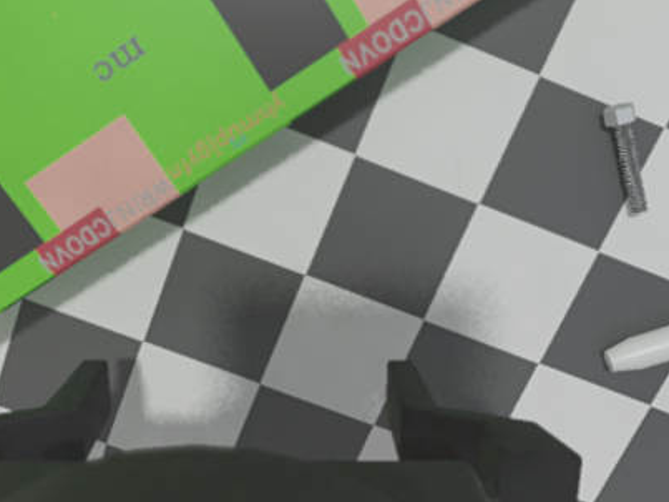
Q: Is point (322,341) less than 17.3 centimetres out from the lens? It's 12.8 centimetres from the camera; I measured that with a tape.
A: yes
